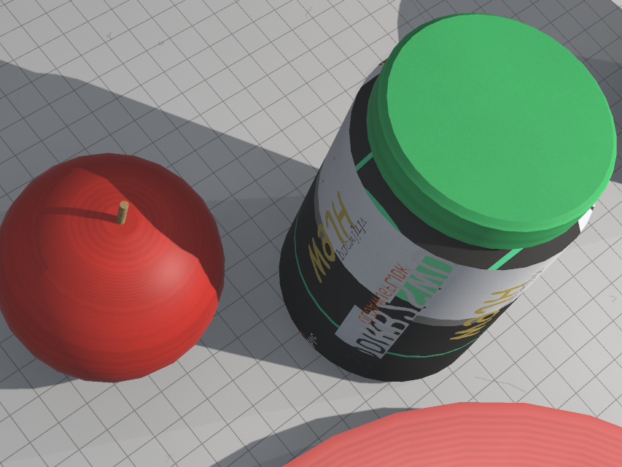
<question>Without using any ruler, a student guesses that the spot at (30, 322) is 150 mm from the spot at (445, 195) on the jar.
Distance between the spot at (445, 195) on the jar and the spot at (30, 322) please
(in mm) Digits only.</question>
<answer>128</answer>
